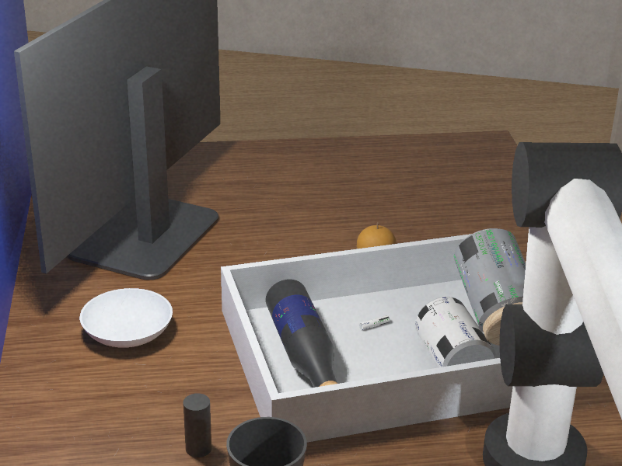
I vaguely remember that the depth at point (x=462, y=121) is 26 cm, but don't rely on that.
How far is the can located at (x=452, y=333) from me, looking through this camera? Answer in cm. 146.4 cm
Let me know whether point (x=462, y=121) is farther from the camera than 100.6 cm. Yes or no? Yes
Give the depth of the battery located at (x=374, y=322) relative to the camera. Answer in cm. 158.7 cm
